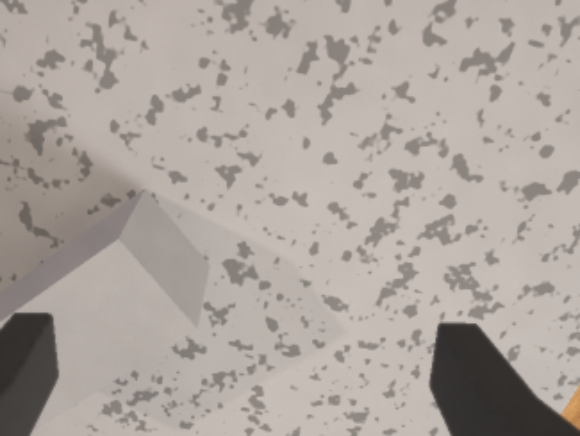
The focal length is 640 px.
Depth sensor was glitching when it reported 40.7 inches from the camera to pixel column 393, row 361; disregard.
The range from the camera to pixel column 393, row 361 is 11.9 inches.
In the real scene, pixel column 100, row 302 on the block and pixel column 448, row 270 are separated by 5.9 inches, point to point.
